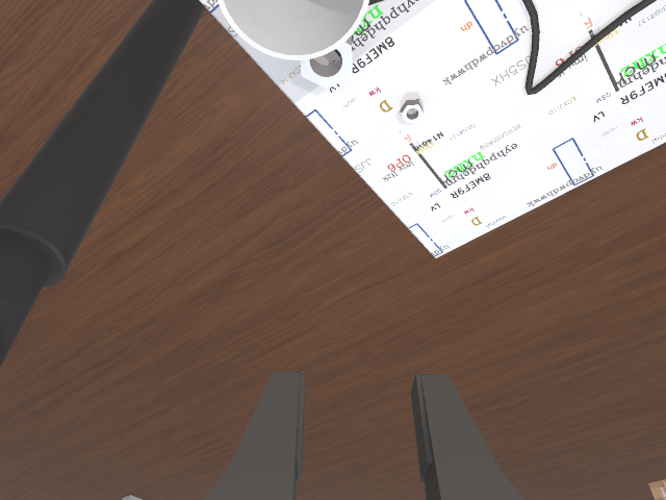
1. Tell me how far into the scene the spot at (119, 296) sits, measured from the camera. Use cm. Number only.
192.2
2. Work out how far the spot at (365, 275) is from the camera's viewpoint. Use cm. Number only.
183
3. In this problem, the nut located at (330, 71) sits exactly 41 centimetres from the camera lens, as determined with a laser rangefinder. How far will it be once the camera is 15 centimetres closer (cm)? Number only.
26
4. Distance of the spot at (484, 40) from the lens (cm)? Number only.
40.3
